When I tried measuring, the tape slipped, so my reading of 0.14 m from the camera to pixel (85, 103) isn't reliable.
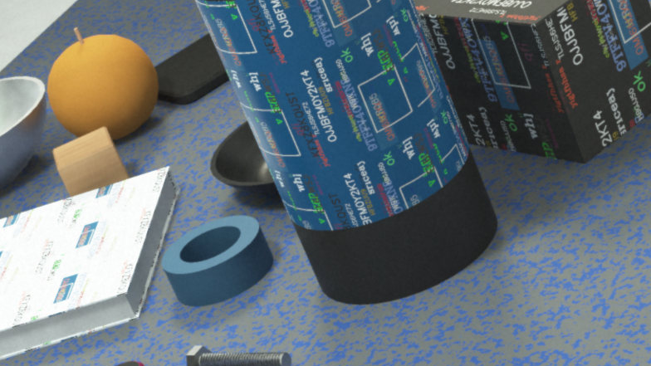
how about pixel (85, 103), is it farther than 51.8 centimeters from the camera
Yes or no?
Yes.
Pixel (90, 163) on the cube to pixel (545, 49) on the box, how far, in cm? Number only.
29.9
